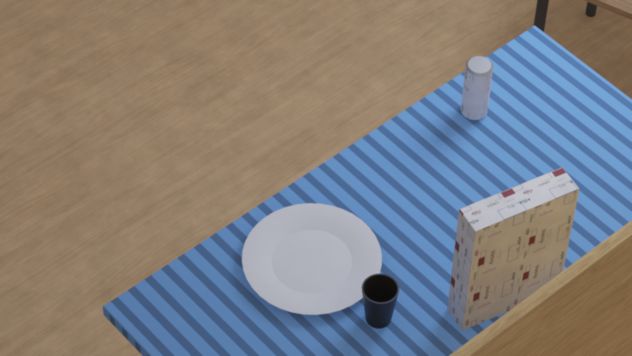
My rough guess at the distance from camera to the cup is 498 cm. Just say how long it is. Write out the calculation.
Depth ≈ 311.5 cm
Opposite edges: (380, 273), (380, 328)
Apparent span = 328 - 273 = 55 px
Focal length ≈ 1760 px
Real span = depth × apparent span / focal length = 311.5 × 55 / 1760 = 9.7 cm
